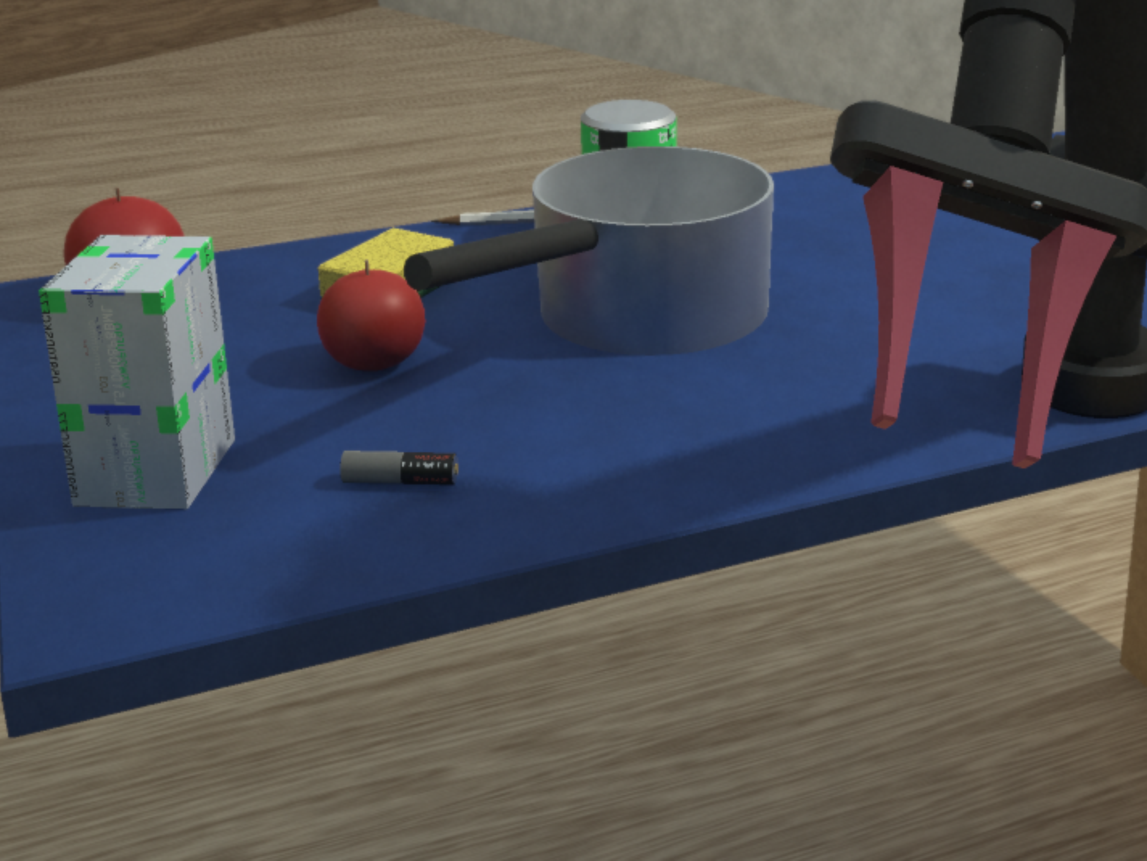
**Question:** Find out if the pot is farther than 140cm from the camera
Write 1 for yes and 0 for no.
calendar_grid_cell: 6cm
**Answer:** 0

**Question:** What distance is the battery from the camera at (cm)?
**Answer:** ~94cm.

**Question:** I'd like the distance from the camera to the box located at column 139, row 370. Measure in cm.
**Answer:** ~89cm.

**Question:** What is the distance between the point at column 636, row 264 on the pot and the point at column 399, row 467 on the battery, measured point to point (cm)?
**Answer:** ~23cm.

